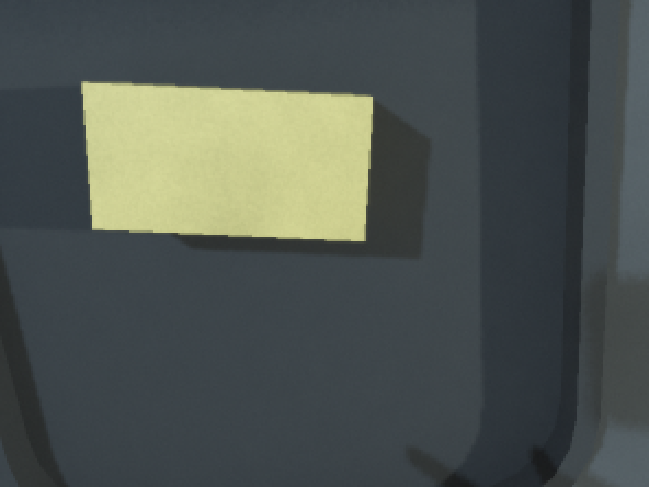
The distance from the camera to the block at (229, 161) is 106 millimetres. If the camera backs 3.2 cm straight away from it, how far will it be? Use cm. That would be 13.8 cm.
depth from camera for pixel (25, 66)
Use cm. 12.4 cm.
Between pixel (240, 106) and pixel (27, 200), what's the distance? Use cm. It comes to 5.1 cm.
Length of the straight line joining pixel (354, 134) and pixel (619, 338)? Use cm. 7.3 cm
